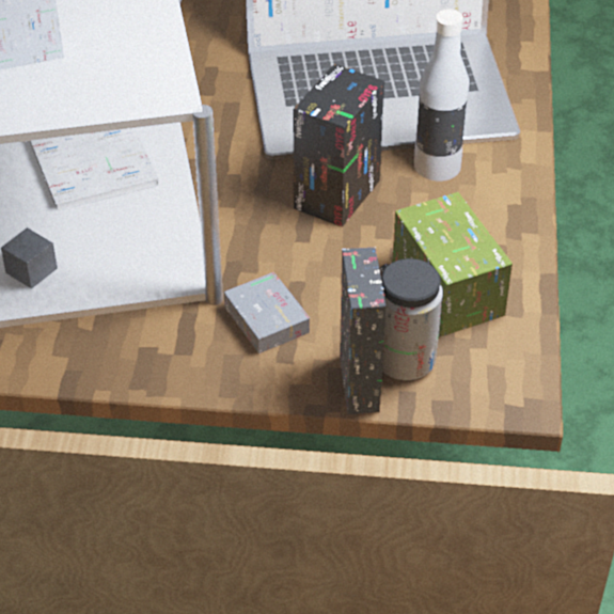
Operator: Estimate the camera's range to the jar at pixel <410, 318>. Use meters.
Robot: 1.6 meters
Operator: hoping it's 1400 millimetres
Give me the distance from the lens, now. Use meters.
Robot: 1.6 meters
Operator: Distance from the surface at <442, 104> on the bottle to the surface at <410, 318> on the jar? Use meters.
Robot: 0.35 meters
